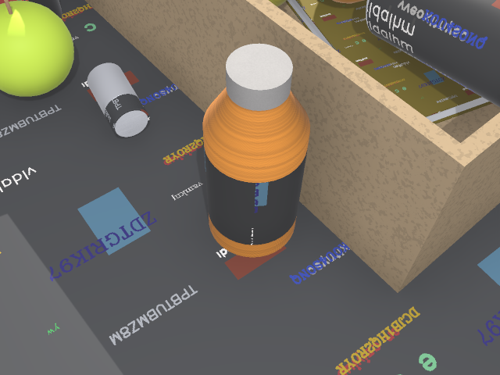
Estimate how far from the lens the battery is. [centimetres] about 39 centimeters
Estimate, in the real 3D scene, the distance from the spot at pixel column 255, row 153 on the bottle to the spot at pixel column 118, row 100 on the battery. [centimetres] about 15 centimeters
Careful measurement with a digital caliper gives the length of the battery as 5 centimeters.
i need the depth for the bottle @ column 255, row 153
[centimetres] about 25 centimeters
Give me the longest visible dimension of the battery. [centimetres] 5 centimeters
